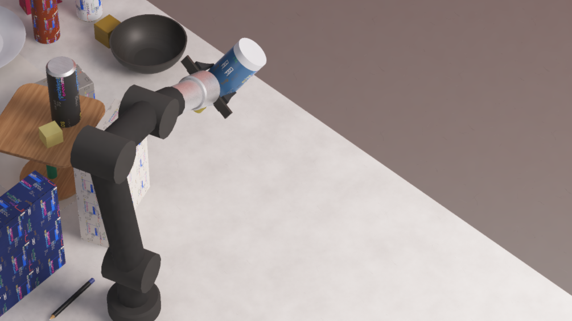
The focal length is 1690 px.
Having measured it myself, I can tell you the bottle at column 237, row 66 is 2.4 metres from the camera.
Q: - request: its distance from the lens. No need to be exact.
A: 2.4 metres
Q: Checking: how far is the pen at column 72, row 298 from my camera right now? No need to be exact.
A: 2.4 metres
